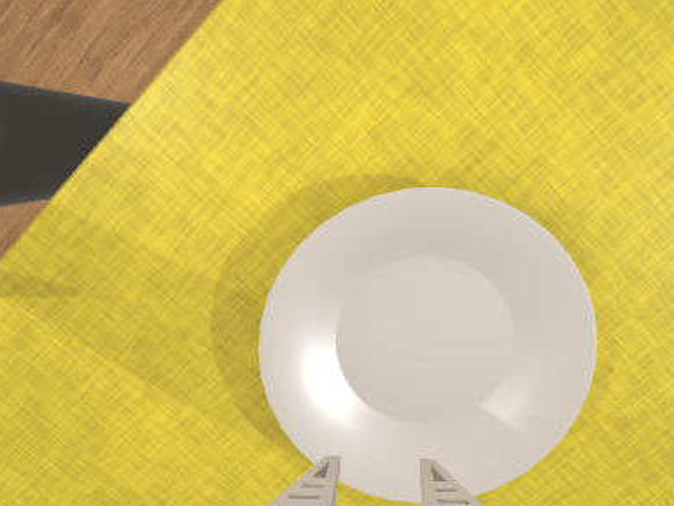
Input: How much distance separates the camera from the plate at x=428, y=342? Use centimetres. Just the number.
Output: 27.5
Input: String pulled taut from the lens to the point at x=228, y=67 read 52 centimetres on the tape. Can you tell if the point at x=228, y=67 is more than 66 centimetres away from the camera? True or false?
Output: false
